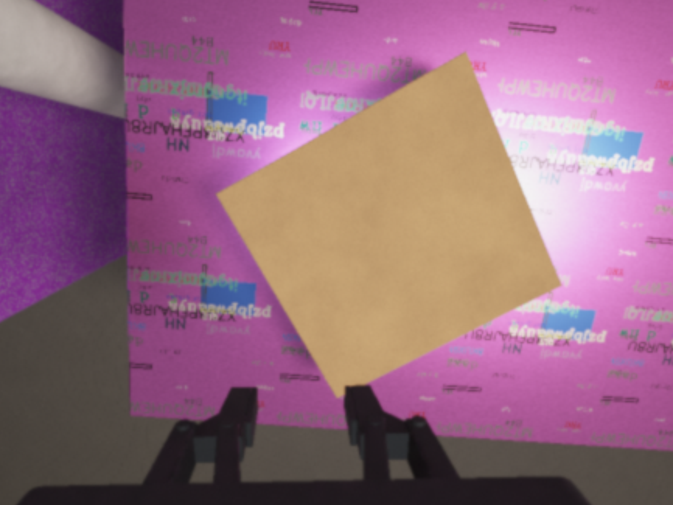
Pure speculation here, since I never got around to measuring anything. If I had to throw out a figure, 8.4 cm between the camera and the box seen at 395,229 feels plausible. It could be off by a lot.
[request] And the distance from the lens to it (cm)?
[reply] 34 cm
